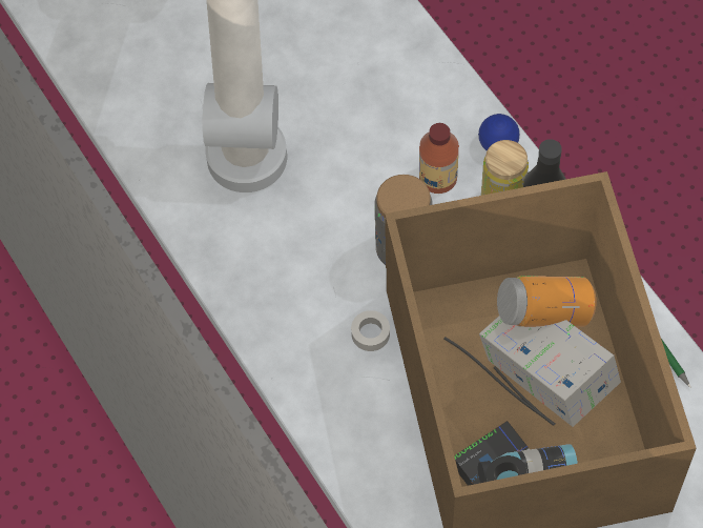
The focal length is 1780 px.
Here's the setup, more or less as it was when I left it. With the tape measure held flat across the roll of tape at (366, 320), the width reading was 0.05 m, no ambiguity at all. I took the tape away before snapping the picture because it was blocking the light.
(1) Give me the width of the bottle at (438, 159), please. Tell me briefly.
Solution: 0.05 m
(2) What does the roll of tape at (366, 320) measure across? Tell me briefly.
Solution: According to the information above, 0.05 m.
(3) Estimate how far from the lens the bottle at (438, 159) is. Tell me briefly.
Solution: Depth: 2.4 m.
